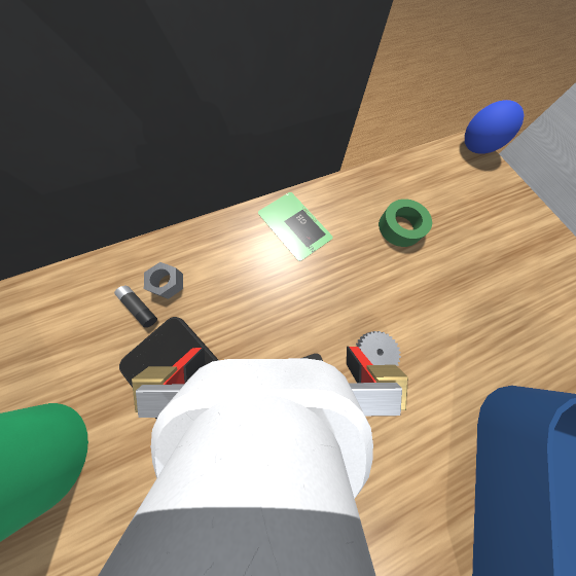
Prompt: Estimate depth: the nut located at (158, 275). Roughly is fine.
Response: 23 centimetres

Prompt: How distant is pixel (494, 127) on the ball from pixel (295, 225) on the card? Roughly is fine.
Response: 28 centimetres

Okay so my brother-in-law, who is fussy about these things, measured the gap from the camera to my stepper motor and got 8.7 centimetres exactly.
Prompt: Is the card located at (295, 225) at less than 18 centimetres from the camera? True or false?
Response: false

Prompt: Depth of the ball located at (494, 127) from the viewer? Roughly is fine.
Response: 26 centimetres

